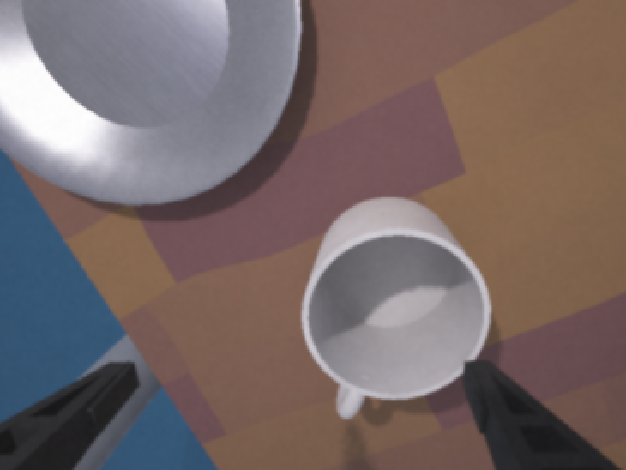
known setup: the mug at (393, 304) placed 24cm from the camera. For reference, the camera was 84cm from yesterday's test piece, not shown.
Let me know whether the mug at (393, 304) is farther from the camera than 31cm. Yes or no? no
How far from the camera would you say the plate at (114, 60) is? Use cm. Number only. 22
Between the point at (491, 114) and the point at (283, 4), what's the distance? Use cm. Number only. 11
